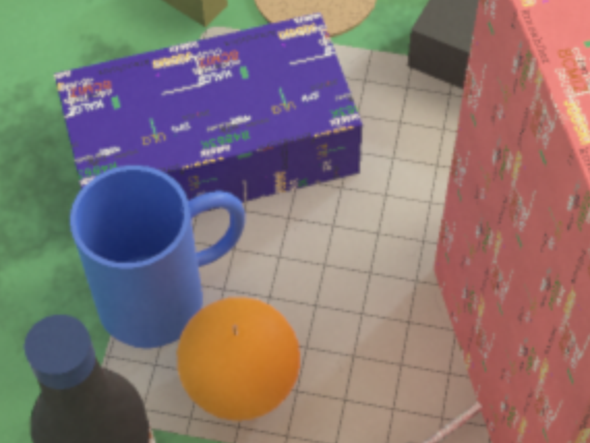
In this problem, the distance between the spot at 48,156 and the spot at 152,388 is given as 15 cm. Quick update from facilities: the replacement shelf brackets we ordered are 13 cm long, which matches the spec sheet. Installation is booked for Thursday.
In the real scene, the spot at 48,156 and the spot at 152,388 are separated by 15 cm, point to point.
